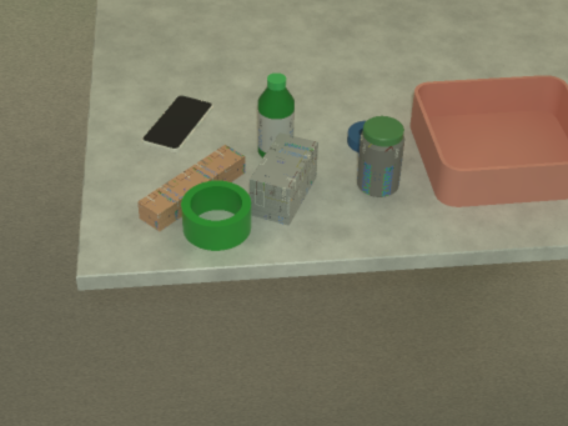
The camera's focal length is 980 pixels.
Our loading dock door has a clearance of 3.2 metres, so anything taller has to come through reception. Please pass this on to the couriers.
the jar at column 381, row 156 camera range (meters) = 1.47
